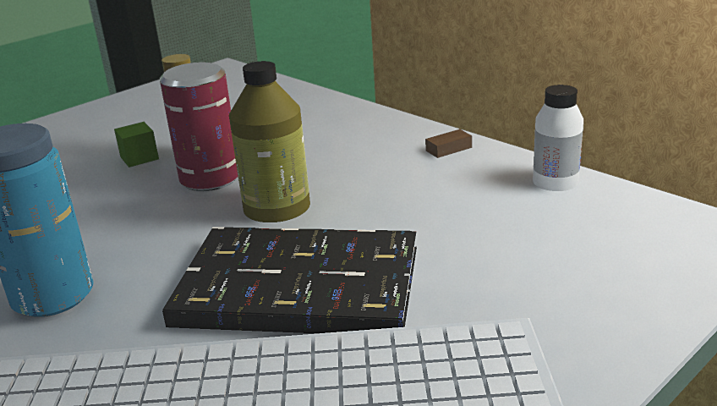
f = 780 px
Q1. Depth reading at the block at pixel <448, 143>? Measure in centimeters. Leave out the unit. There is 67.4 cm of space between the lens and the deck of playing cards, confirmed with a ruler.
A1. 85.5

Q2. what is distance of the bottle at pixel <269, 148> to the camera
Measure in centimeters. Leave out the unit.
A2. 71.5

